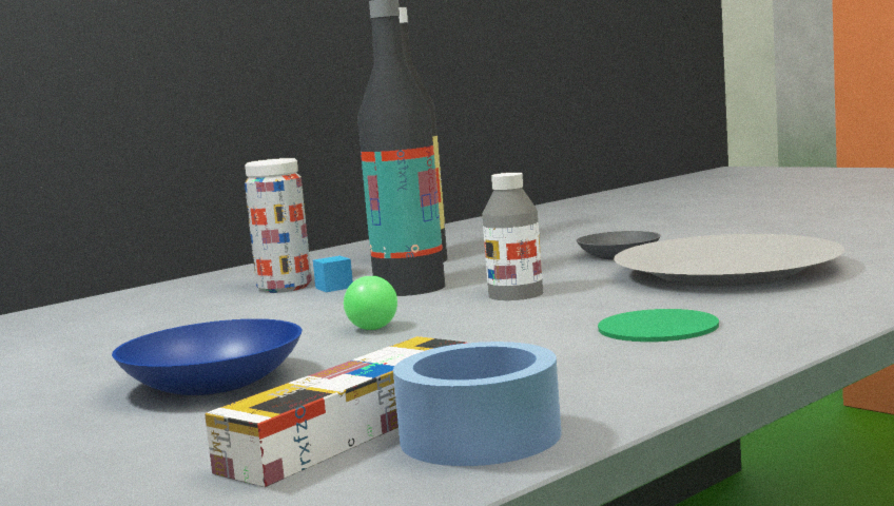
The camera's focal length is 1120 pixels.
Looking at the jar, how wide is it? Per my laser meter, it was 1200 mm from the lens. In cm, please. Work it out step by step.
Distance = 120.0 cm (given)
Edges: (250, 228), (305, 222)
Apparent span = √((305 - 250)² + (228 - 222)²) = 55 px
True span = distance · apparent span / focal length = 120.0 · 55 / 1120 = 5.9 cm
